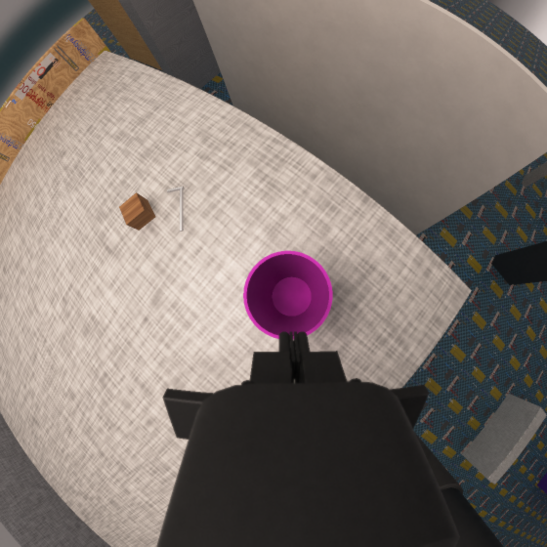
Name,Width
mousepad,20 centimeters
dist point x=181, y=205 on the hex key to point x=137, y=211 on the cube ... 6.3 centimeters
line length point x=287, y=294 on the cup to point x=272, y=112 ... 90.7 centimeters
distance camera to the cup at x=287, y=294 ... 33.2 centimeters
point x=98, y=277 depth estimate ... 36.8 centimeters
